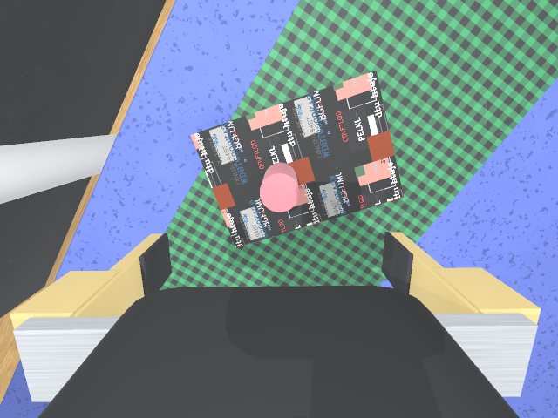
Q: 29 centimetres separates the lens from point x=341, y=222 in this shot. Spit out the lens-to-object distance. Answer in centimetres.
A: 29 centimetres
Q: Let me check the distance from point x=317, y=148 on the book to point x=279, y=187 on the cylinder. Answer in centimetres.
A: ~6.5 centimetres
